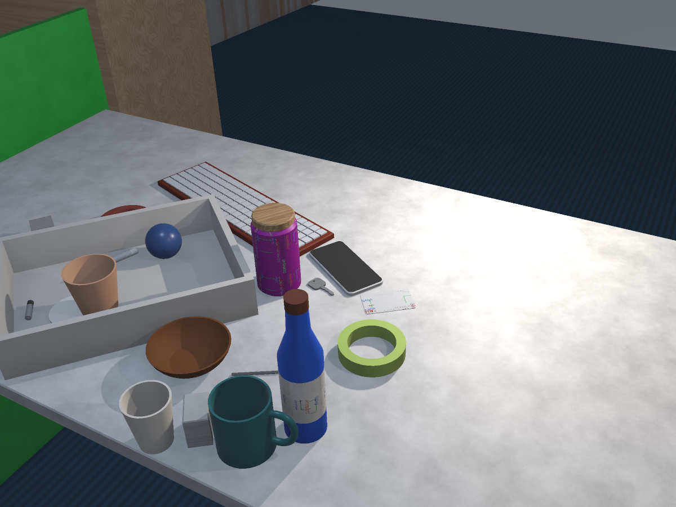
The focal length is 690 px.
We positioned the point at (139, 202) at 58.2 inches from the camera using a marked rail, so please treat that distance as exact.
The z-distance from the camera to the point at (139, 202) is 58.2 inches.
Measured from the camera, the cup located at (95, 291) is 43.8 inches away.
